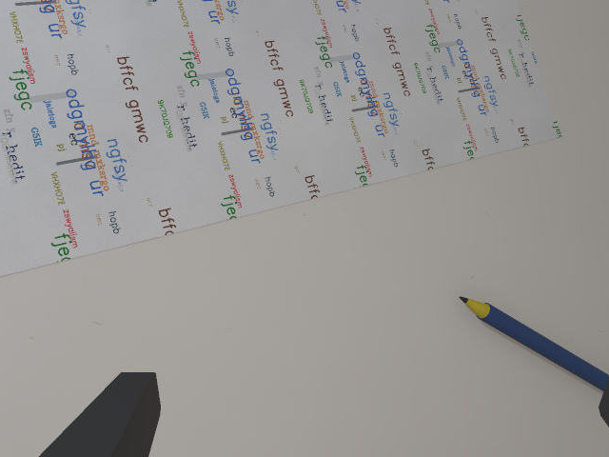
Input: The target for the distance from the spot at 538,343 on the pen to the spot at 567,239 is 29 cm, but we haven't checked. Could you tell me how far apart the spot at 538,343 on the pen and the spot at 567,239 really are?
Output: Straight line: 6.1 cm.
